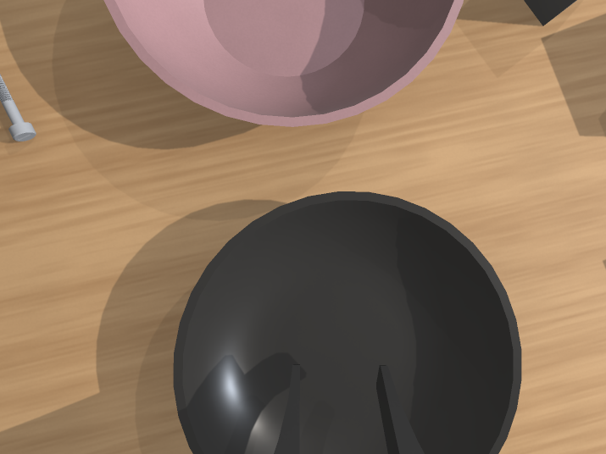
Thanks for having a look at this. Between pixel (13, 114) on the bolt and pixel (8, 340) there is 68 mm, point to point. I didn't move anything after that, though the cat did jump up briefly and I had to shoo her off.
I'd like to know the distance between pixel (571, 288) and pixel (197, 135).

I get 133 mm.

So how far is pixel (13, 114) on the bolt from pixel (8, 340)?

The answer is 68 mm.

